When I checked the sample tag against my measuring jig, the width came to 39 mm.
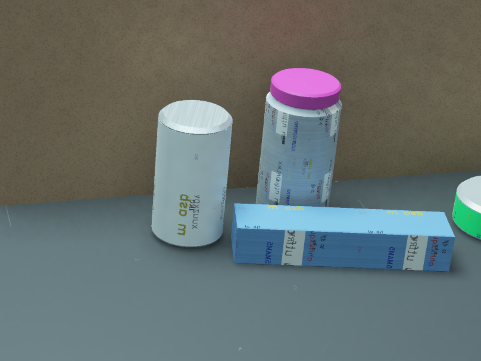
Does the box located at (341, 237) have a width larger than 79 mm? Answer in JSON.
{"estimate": false}
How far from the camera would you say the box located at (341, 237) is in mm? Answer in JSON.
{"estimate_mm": 1109}
